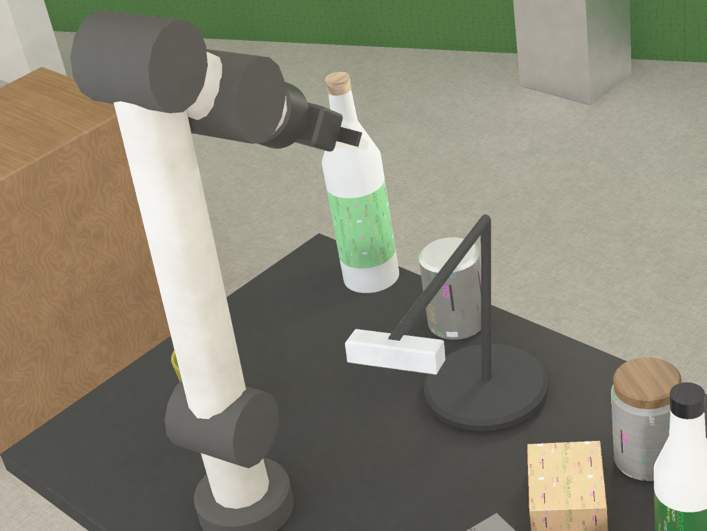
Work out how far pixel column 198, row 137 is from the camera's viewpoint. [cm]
The camera is 386.5 cm from pixel column 198, row 137.
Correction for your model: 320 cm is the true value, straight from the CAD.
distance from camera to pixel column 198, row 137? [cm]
The answer is 320 cm.
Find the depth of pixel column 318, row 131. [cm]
106.6 cm.
